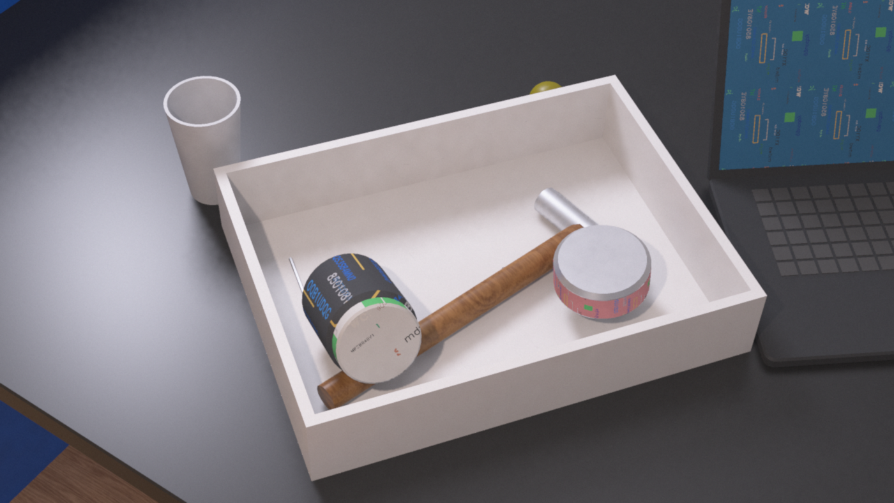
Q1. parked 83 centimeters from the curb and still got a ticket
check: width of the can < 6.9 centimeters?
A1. no

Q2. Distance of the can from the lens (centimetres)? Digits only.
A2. 116.4

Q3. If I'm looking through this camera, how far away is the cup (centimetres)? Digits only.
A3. 121.8

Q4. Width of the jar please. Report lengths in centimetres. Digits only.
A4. 7.6

